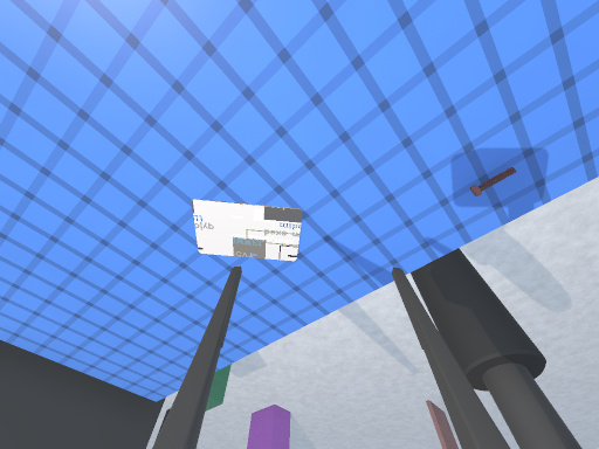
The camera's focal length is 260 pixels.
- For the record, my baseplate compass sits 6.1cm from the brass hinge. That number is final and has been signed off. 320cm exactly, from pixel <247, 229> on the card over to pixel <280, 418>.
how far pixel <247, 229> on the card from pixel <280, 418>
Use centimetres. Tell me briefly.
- It comes to 320cm.
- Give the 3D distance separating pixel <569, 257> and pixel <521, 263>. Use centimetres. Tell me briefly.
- 27.7cm
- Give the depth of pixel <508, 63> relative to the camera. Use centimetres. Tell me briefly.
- It's 19.5cm away.
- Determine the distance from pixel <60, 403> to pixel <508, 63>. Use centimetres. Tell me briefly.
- I get 70.1cm.
